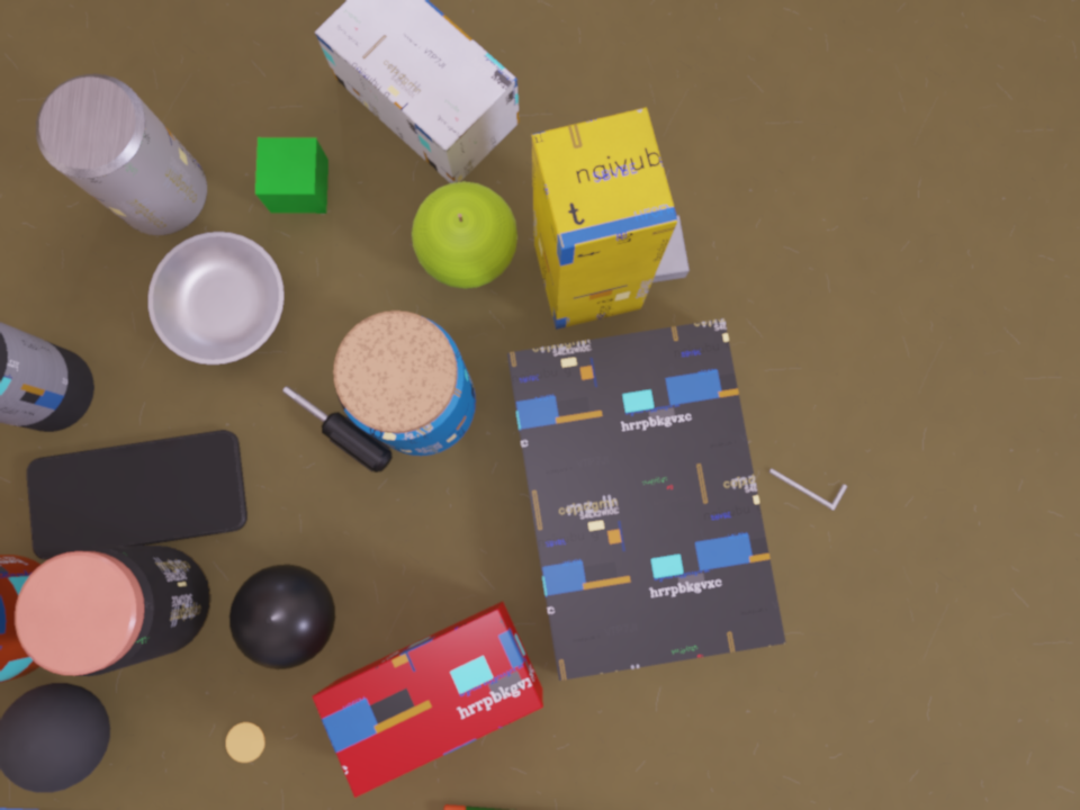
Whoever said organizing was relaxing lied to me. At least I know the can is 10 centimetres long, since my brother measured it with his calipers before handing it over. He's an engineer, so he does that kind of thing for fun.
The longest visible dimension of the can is 10 centimetres.
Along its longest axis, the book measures 17 centimetres.
